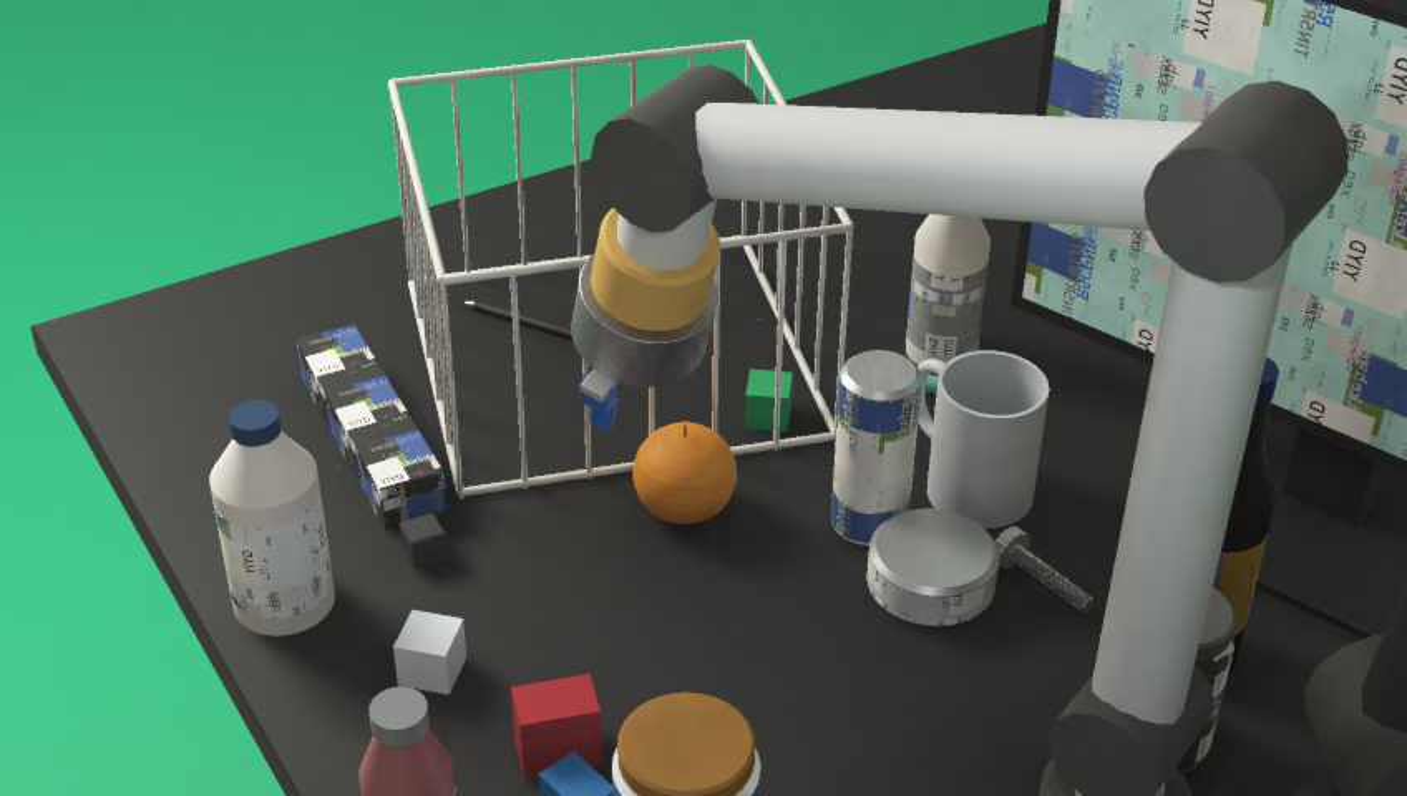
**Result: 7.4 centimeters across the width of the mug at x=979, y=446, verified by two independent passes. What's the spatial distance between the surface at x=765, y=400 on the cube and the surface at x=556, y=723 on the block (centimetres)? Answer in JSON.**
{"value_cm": 35.7}

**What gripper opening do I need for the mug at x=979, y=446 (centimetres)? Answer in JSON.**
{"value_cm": 7.4}

